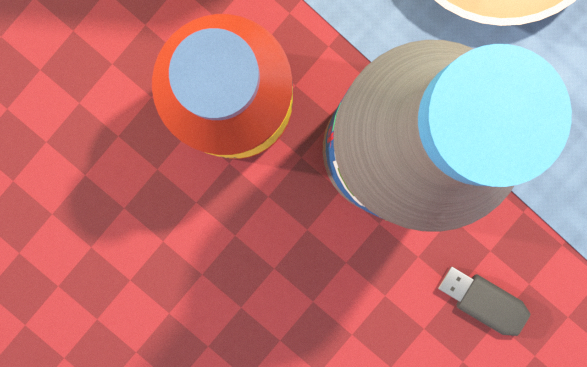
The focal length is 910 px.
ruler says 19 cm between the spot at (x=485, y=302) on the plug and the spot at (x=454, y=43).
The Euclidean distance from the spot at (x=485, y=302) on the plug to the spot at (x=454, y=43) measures 19 cm.
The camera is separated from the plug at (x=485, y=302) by 46.6 cm.
